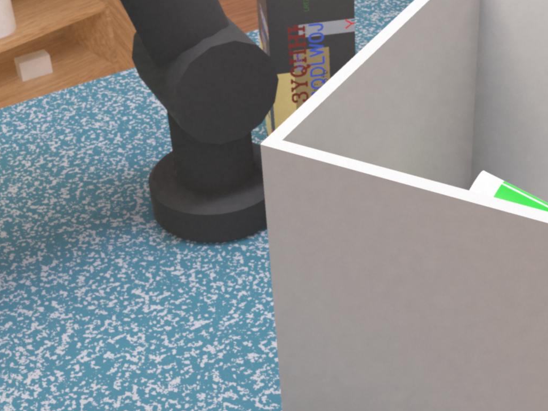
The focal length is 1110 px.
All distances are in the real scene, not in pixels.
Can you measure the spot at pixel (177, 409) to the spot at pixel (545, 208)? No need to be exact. 11 in.
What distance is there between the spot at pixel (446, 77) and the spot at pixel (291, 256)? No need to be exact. 9 in.
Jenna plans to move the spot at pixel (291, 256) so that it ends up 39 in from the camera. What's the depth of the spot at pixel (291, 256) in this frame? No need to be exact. 25 in.
